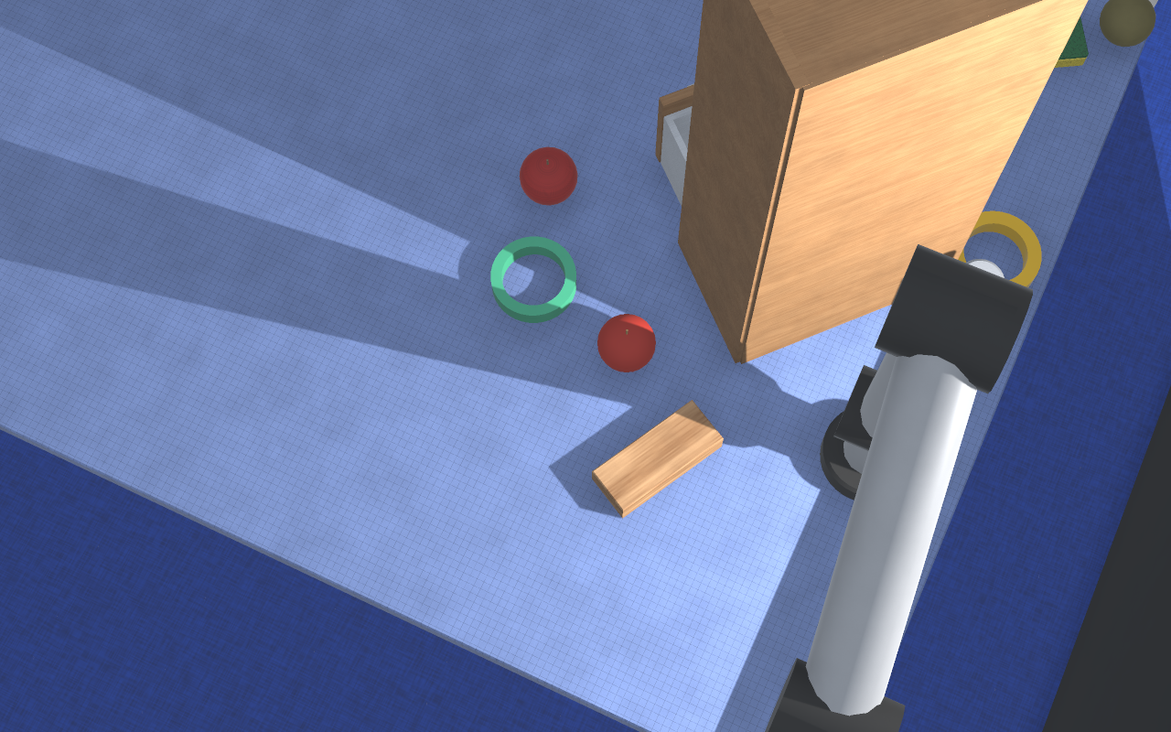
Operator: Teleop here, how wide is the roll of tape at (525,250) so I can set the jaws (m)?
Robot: It's about 0.1 meters across.
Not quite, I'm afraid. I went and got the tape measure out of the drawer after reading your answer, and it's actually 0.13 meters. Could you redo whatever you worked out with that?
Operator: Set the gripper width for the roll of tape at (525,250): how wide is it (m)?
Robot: The answer is 0.13 meters.
